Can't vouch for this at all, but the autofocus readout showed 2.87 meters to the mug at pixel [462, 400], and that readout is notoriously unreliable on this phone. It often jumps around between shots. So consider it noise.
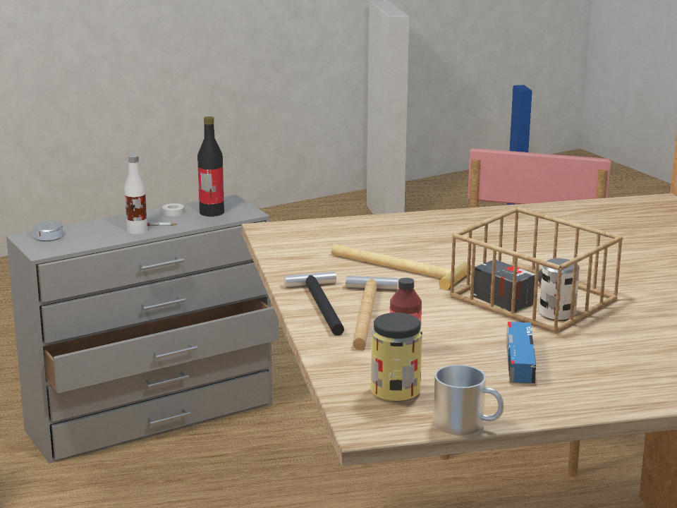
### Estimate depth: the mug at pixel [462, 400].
~2.2 meters

